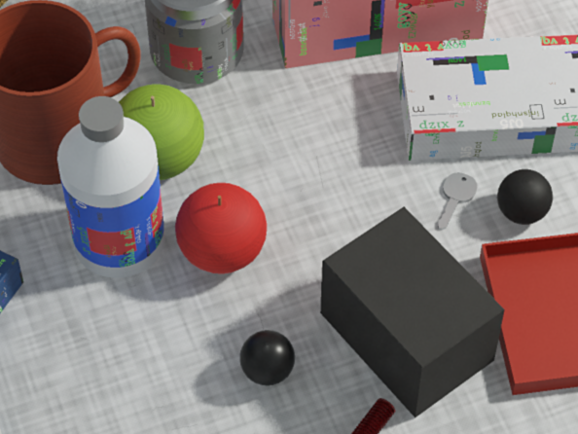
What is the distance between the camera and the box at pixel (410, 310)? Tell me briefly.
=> The box at pixel (410, 310) is at a depth of 119.4 centimetres.
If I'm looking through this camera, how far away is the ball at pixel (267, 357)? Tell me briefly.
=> The distance between the lens and the ball at pixel (267, 357) is 121.8 centimetres.
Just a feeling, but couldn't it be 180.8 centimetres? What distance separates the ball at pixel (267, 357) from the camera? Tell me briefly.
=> The camera is separated from the ball at pixel (267, 357) by 121.8 centimetres.
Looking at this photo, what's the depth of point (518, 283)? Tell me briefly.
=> Along the camera's viewing axis, point (518, 283) is 129.1 centimetres out.
